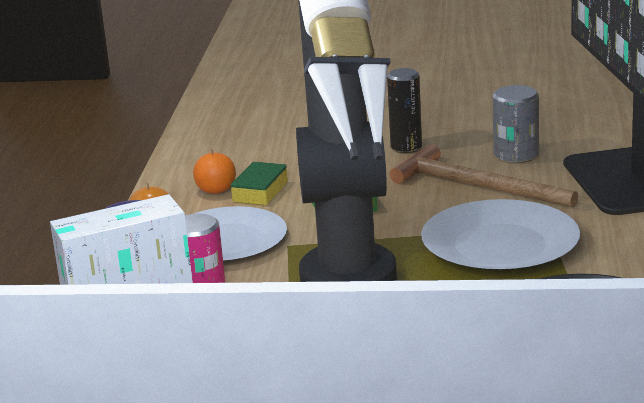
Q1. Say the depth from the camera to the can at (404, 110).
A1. About 233 centimetres.

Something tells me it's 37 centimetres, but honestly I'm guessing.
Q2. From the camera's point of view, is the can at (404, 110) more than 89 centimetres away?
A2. Yes.

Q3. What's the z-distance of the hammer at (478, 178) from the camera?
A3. About 221 centimetres.

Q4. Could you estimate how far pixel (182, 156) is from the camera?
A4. About 242 centimetres.

